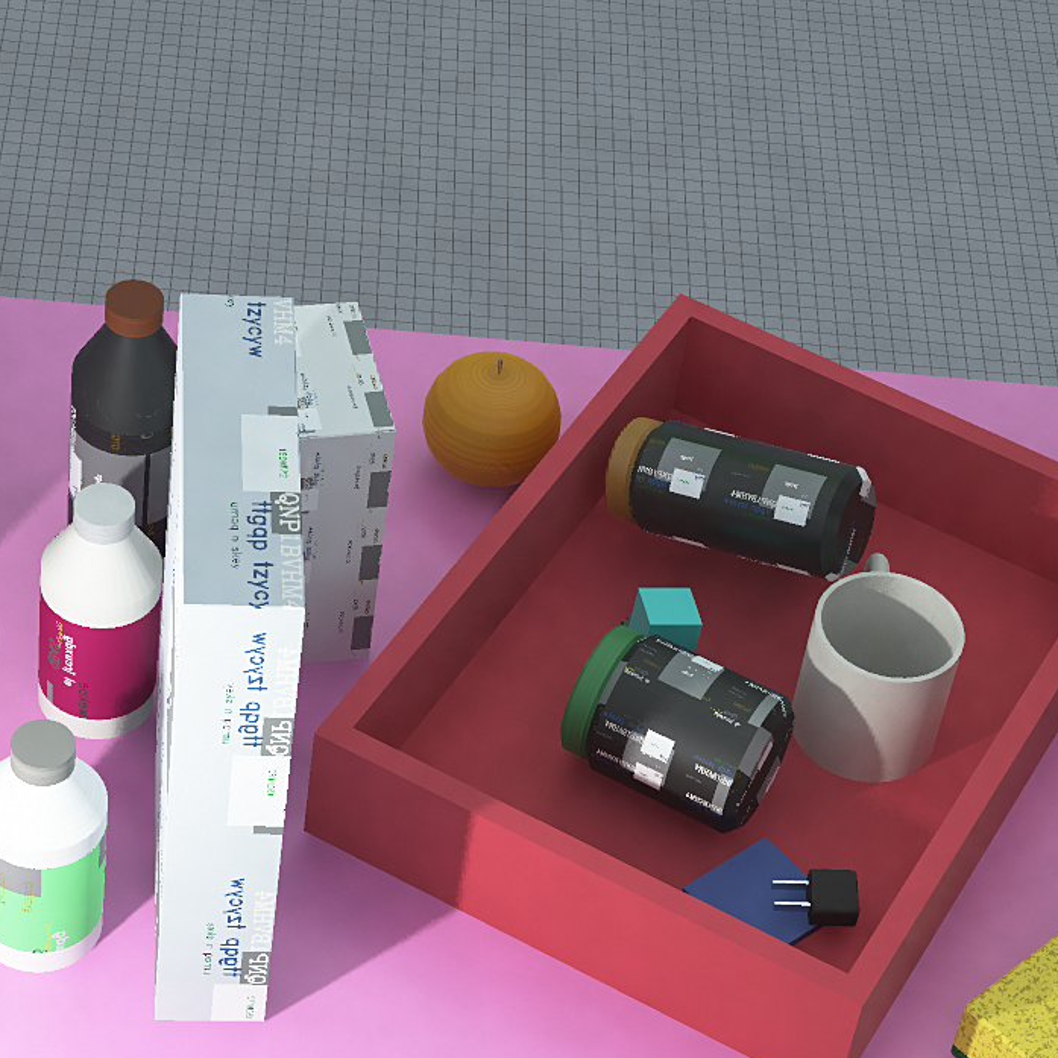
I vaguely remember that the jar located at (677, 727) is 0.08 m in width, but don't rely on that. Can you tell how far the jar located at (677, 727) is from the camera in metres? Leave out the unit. 1.75
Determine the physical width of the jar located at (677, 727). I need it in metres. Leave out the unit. 0.07
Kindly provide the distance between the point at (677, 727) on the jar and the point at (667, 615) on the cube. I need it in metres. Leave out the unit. 0.09
